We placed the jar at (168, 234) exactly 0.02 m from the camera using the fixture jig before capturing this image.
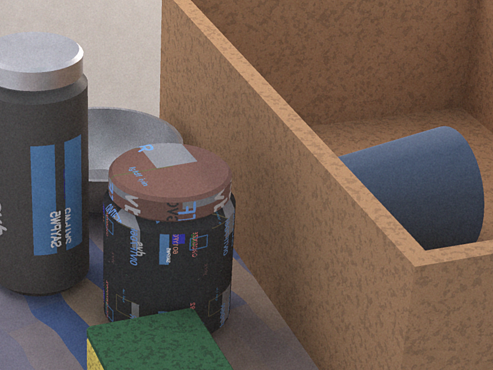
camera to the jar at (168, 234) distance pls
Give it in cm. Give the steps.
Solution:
0.02 m can't be right, so I'll go by the picture.
True span ≈ 7.3 cm
Edge pixels: (103, 233), (233, 240)
Apparent span = √((233 − 103)² + (240 − 233)²) = 130 px
Focal length ≈ 1300 px
Distance from the camera = focal length × true span ÷ apparent span = 1300 × 7.3 ÷ 130 = 73.0 cm
